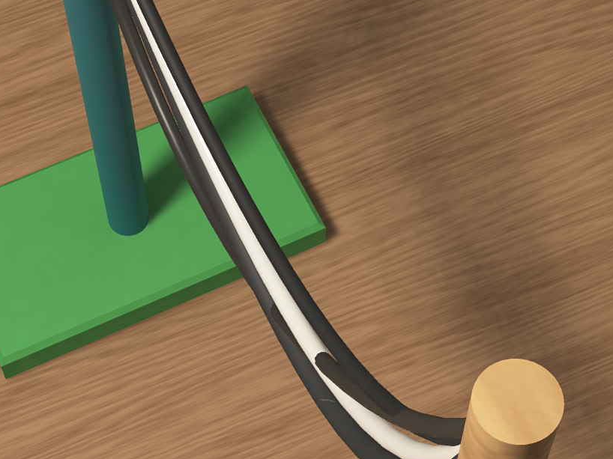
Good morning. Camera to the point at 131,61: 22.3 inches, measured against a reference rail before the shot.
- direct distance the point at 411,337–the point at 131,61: 5 inches.
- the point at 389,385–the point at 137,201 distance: 3.5 inches.
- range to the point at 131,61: 22.3 inches.
